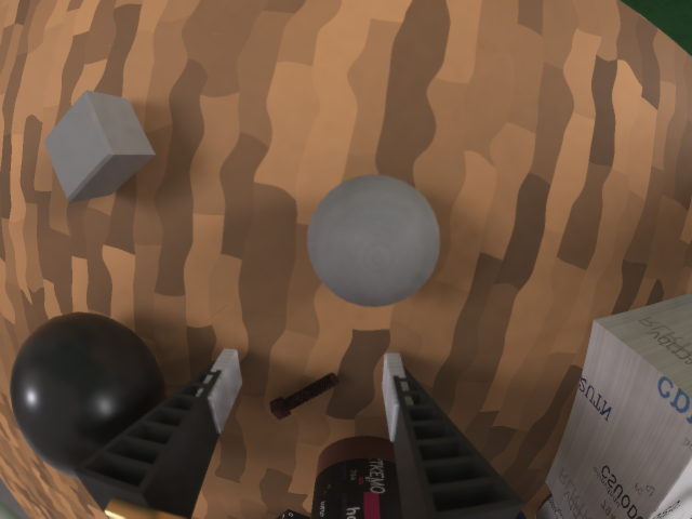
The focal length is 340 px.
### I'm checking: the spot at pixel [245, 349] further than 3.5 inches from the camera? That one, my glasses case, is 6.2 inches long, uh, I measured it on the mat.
yes

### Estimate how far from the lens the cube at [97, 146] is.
approximately 3.3 inches

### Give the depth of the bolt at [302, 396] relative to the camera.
approximately 5.2 inches

